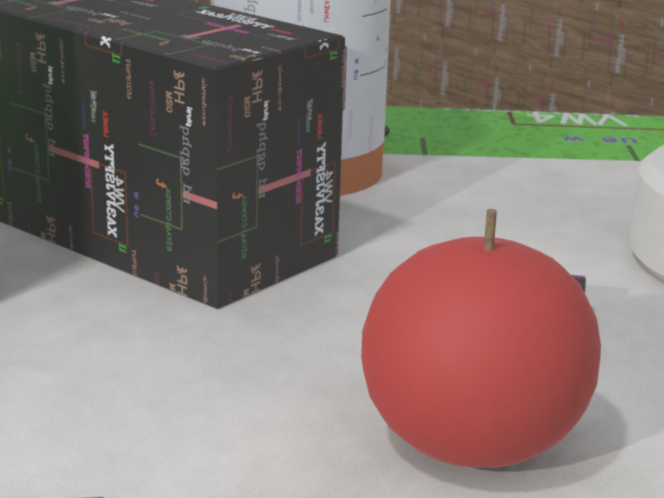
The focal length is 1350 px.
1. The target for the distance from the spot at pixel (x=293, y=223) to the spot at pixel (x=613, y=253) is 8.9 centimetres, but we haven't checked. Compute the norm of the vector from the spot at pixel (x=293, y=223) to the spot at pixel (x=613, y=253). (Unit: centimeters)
roughly 11.9 centimetres
